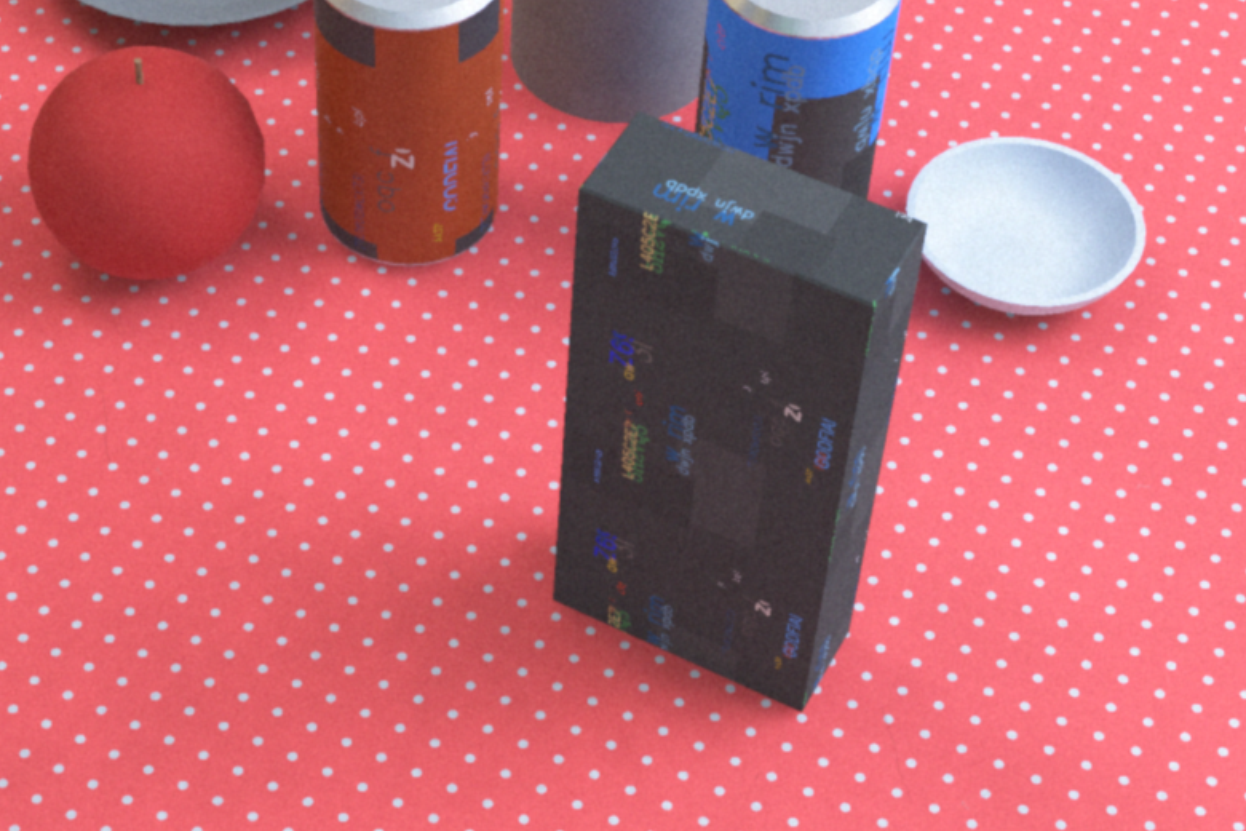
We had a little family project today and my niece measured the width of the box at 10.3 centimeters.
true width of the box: 10.3 centimeters
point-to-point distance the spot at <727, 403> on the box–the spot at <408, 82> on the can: 21.4 centimeters
